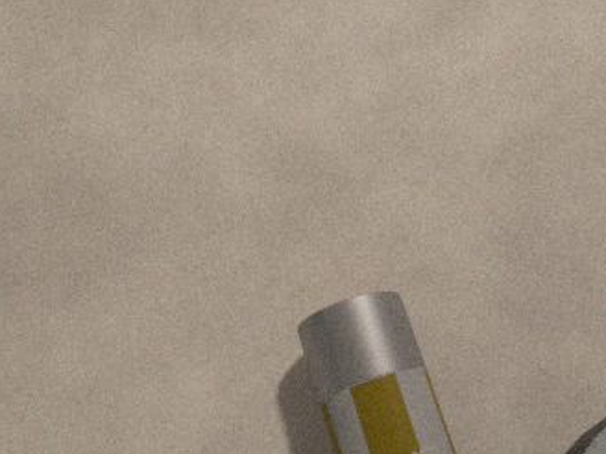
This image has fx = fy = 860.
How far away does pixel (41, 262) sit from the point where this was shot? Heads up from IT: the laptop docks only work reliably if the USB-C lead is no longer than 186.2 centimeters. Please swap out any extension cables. 23 centimeters
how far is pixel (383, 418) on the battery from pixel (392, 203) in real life 6.5 centimeters
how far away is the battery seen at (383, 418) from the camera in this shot 18.6 centimeters
